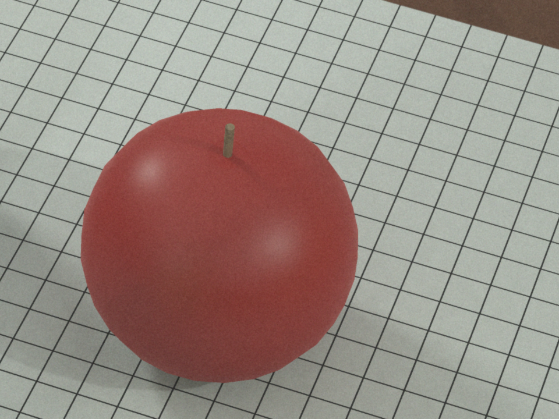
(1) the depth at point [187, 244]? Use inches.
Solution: 26.5 inches.
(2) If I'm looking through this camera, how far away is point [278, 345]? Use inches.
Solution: 27.1 inches.
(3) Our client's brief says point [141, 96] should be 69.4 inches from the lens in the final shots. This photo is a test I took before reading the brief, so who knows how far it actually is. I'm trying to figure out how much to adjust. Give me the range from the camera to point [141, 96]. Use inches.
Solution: 31.4 inches.
